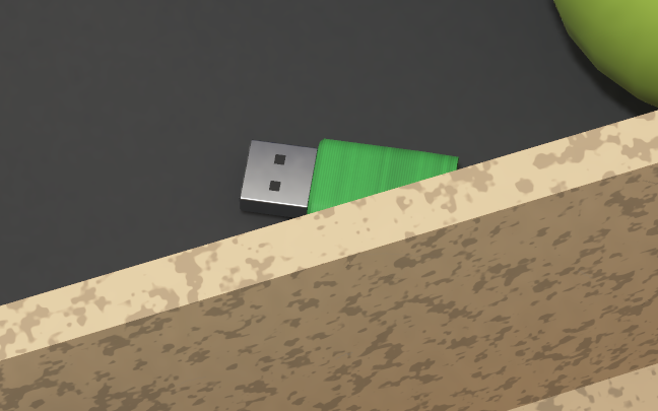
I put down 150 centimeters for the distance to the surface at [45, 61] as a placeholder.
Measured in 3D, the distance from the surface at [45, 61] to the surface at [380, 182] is 6.7 centimeters.
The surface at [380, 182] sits 51.2 centimeters from the camera.
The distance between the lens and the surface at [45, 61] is 53.4 centimeters.
